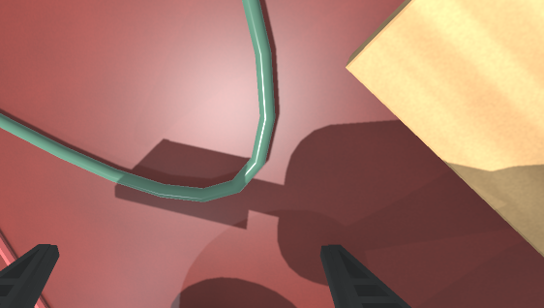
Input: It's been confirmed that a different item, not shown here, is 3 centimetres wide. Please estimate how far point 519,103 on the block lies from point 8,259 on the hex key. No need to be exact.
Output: 19 centimetres
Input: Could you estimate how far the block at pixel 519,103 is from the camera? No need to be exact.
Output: 9 centimetres
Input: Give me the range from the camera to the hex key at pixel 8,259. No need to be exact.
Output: 17 centimetres
